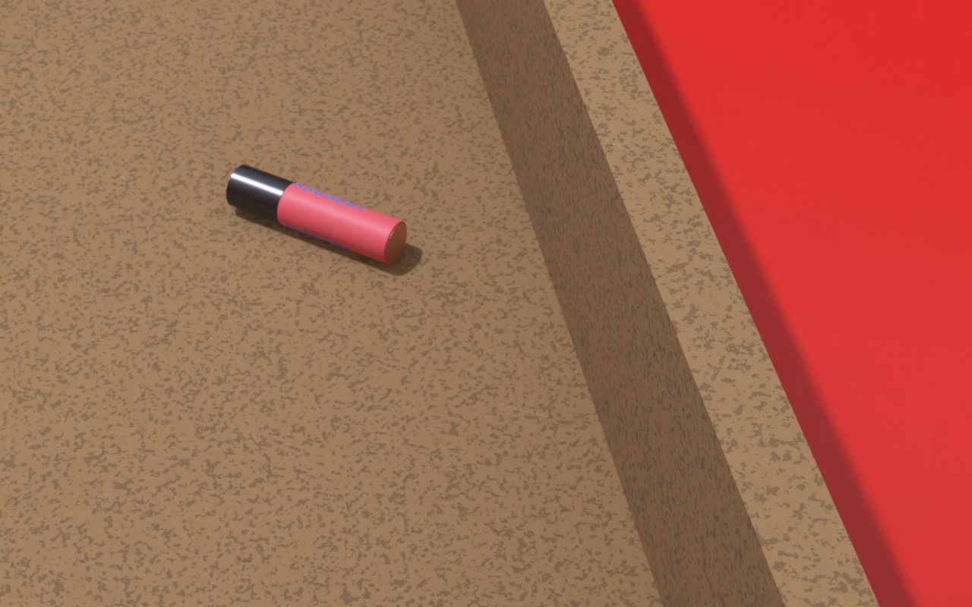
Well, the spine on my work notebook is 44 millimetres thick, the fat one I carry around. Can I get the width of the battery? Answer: 10 millimetres
